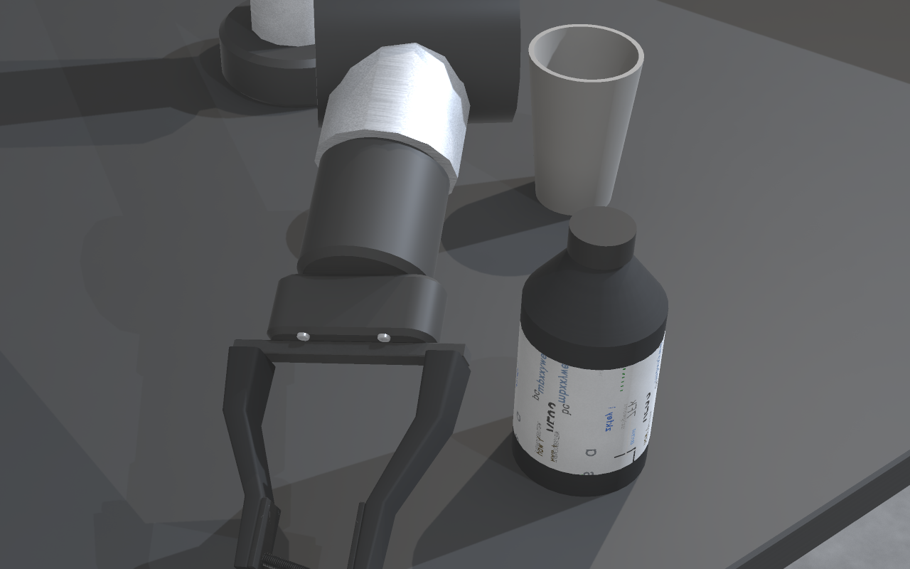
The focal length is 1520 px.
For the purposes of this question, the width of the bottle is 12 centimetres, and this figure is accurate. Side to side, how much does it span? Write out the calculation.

Real size: about 12.0 cm, as given
No estimate is needed, so the answer is 12.0 cm.
